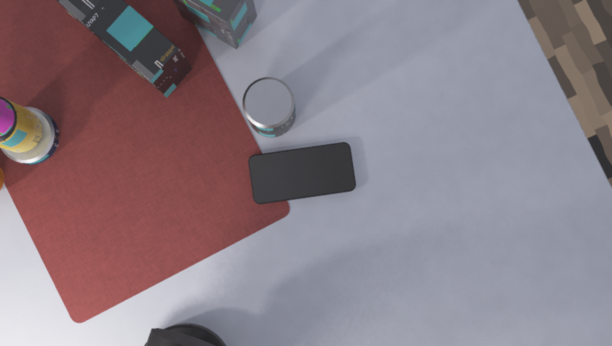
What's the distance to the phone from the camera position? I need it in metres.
1.33m
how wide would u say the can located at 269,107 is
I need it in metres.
0.07m
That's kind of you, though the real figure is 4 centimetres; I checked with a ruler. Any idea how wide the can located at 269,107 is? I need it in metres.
0.04m
